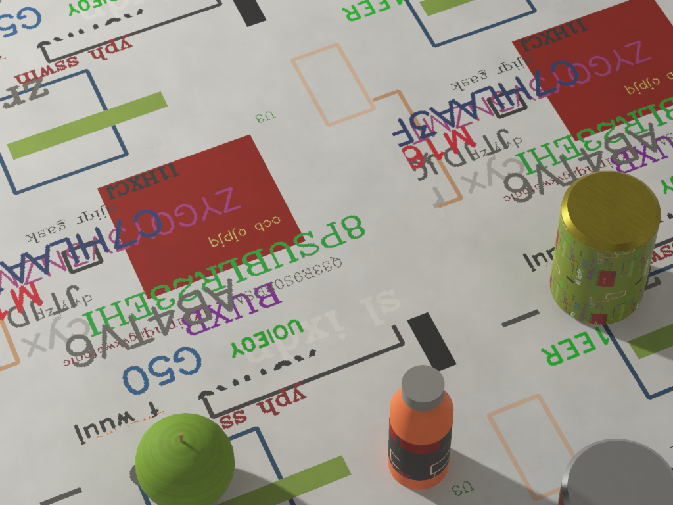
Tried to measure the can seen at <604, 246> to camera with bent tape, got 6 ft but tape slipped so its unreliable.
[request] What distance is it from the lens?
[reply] Roughly 5 ft from the viewpoint.
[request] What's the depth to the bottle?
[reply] It's 4 ft away.
